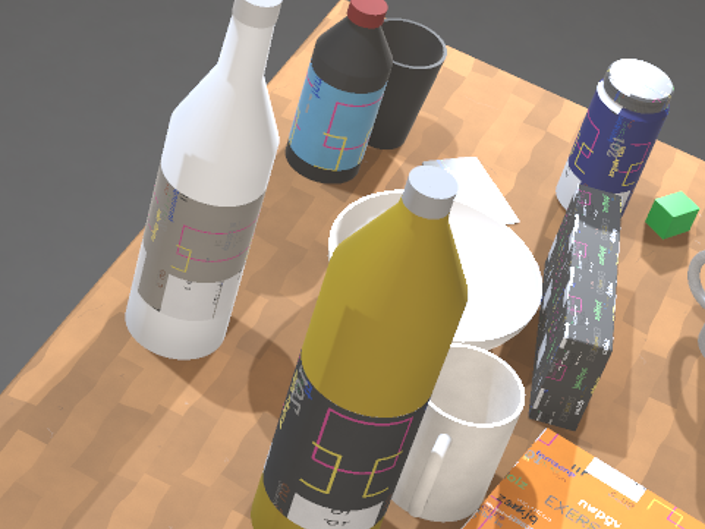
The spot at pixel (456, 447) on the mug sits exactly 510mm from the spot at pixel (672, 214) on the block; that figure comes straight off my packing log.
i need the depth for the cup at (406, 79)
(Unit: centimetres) Measured from the camera, the cup at (406, 79) is 197 centimeters away.
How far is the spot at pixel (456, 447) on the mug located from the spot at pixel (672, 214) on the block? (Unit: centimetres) Between the spot at pixel (456, 447) on the mug and the spot at pixel (672, 214) on the block, the distance is 51 centimeters.
